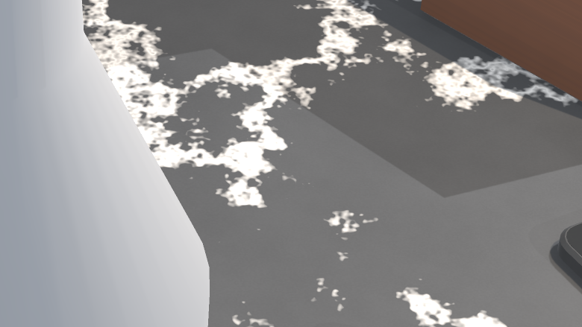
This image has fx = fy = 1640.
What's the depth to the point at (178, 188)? 60.1 centimeters, roughly.
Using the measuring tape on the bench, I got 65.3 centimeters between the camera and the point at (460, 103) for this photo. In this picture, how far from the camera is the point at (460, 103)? The stated value is 65.3 centimeters.
